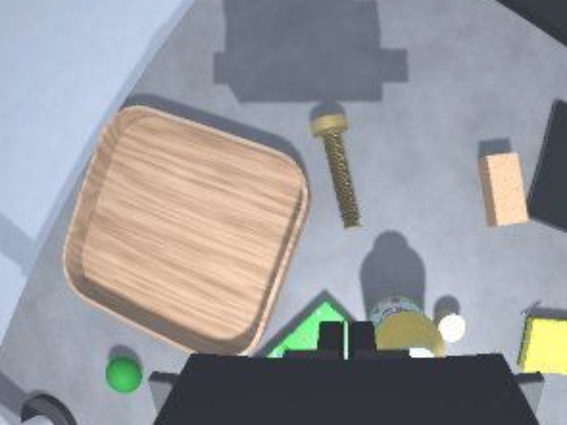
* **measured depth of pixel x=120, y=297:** 49.2 cm
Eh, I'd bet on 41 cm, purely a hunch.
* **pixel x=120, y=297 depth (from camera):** 49.2 cm
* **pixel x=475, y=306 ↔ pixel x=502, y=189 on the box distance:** 12.8 cm
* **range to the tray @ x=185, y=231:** 48.2 cm
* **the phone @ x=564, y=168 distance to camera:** 41.4 cm
